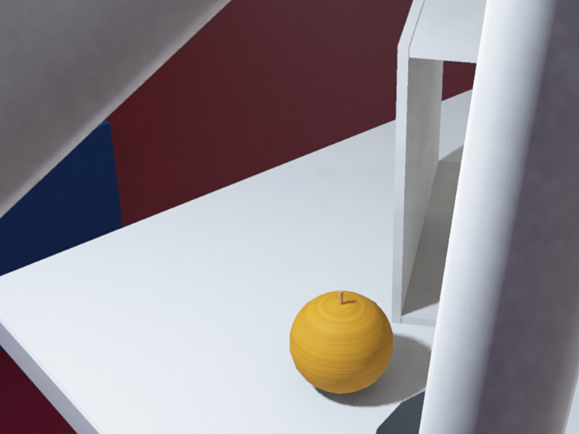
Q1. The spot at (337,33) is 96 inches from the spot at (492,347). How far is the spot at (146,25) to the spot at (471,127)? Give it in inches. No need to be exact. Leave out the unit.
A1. 7

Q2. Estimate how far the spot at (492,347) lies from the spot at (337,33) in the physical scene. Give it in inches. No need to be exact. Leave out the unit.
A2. 96

